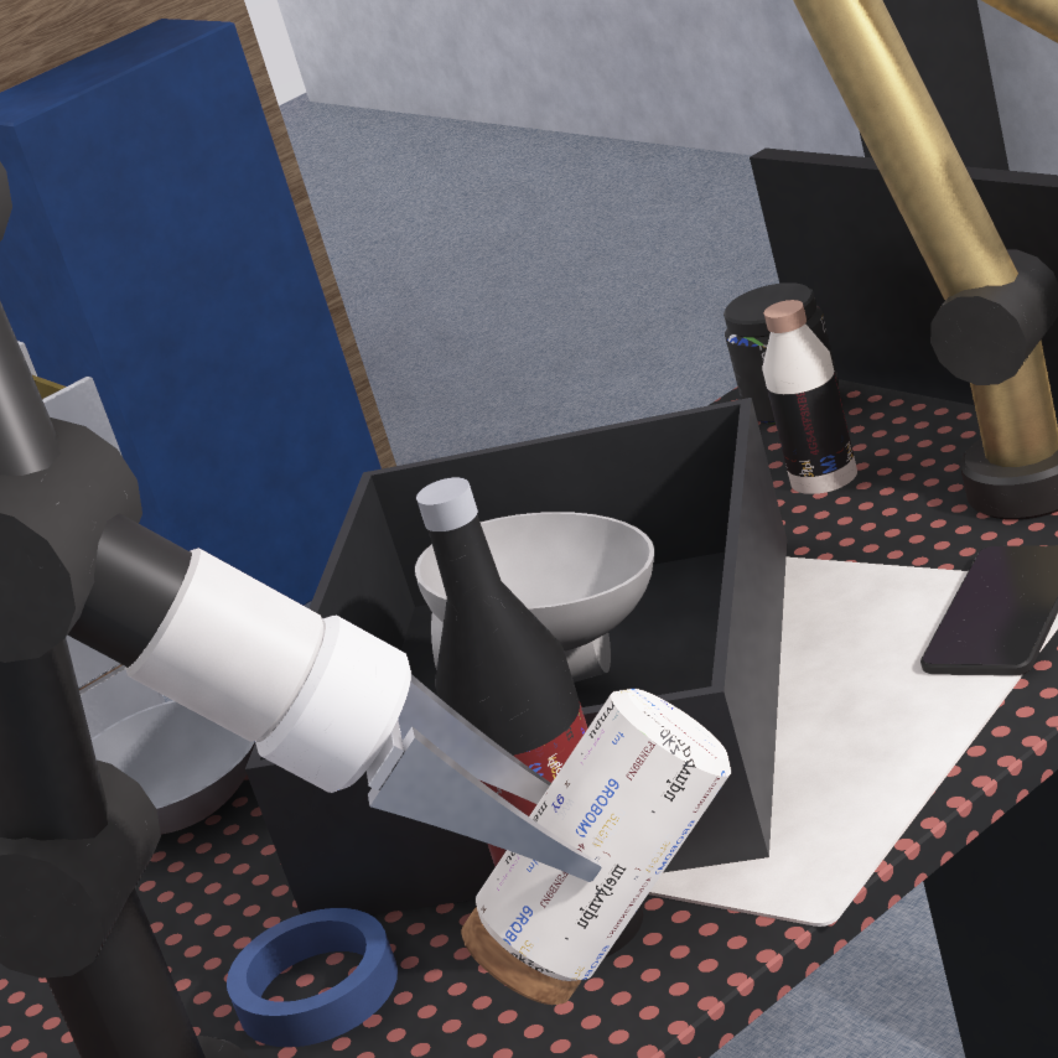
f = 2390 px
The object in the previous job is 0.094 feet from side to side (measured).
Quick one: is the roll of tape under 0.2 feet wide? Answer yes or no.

no

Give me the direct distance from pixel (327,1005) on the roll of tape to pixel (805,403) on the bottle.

2.1 feet

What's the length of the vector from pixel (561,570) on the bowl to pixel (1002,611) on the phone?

1 foot

